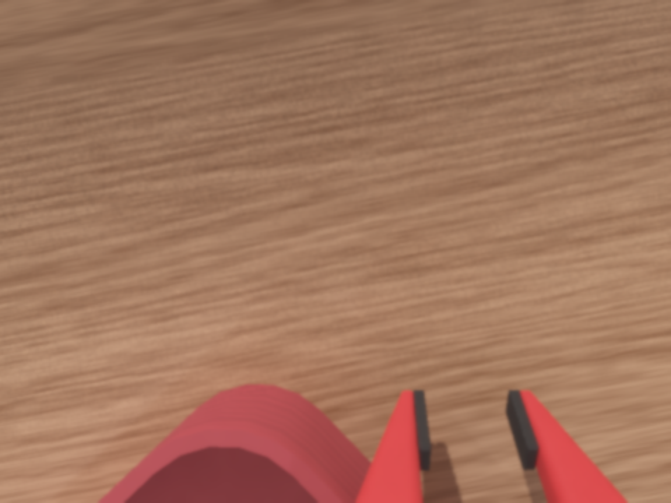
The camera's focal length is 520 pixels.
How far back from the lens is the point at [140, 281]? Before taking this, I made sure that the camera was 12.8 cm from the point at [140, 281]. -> 12.8 cm.
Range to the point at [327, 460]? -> 10.6 cm.
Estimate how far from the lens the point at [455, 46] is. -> 12.1 cm.
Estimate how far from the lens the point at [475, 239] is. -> 12.2 cm.
